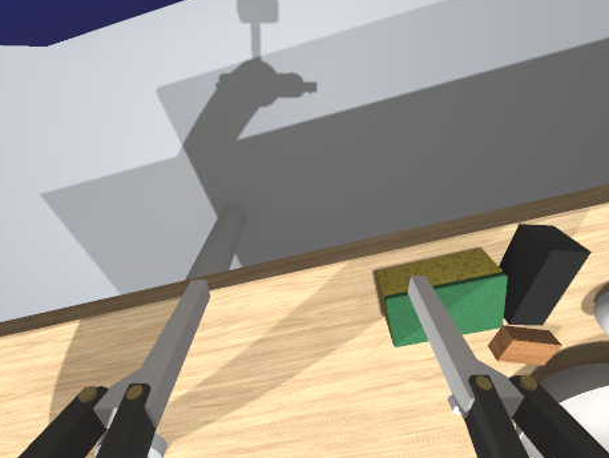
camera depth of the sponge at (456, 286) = 229mm
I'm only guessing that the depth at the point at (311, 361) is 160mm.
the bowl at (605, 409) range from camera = 379mm
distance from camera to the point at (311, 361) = 343mm
